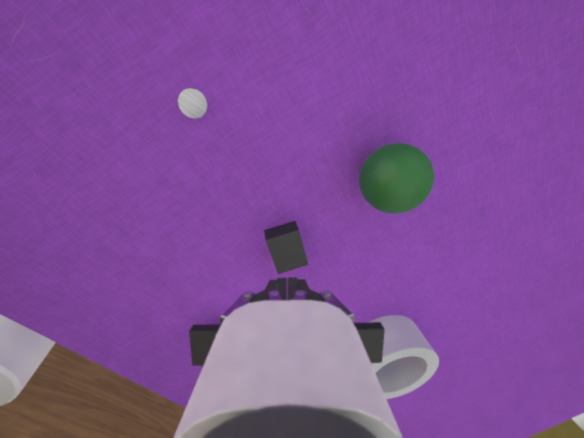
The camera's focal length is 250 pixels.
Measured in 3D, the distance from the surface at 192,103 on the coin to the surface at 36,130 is 10.7 cm.
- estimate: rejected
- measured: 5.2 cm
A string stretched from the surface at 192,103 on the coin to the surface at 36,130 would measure 5.2 cm.
